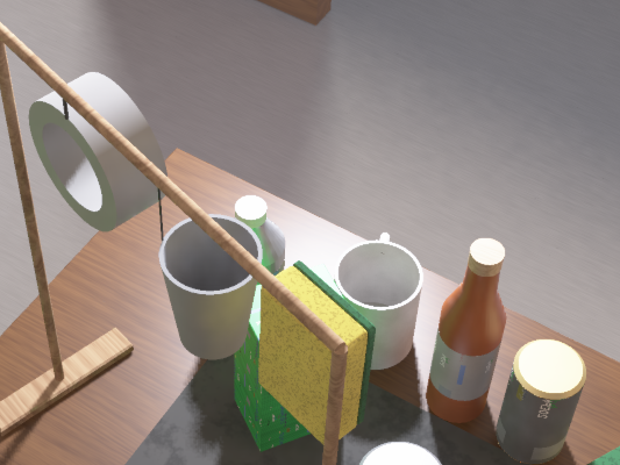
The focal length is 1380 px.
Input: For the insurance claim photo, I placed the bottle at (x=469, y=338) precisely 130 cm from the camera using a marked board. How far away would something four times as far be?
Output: 520 cm
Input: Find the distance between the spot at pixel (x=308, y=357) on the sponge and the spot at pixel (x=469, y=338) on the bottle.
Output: 42.4 cm
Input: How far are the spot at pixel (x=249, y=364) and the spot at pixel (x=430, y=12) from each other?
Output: 194.1 cm
